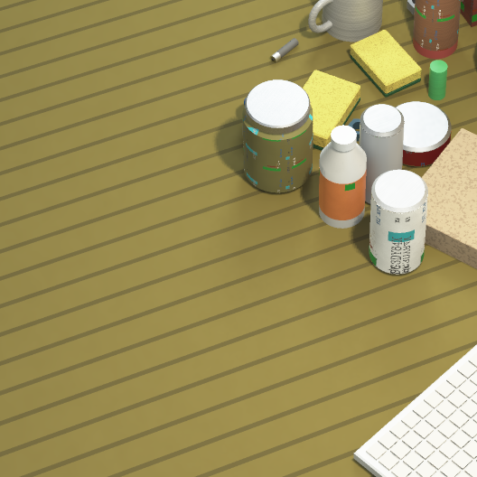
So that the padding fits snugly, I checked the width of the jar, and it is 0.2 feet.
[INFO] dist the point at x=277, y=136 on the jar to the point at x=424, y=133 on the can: 0.5 feet
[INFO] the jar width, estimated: 0.2 feet
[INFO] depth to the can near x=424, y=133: 6.7 feet
